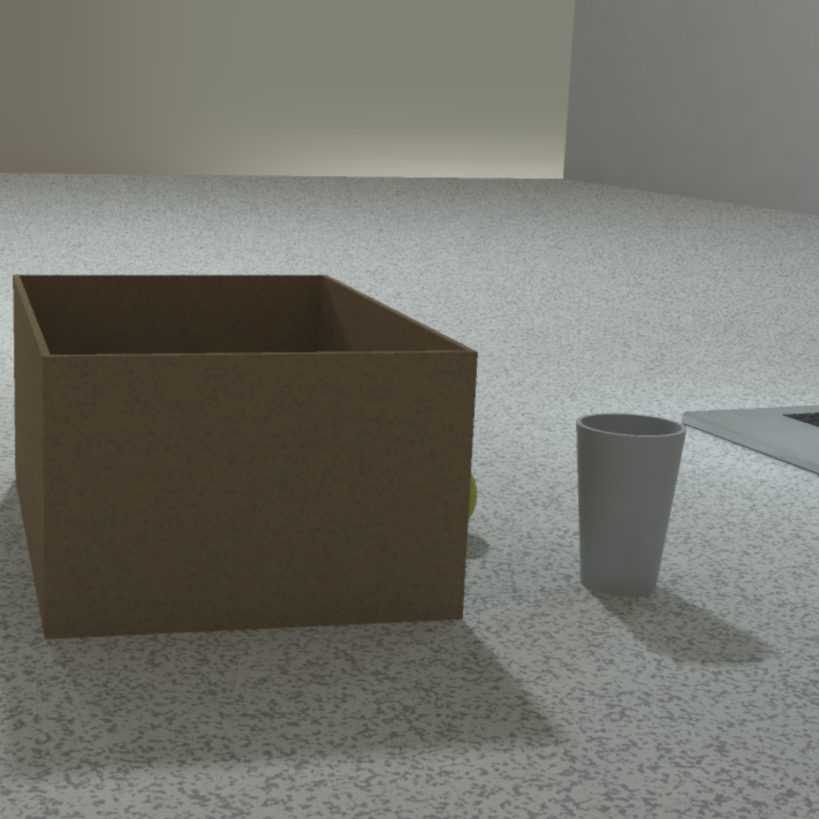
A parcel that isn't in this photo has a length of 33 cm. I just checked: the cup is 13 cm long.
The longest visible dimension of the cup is 13 cm.
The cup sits 103 cm from the camera.
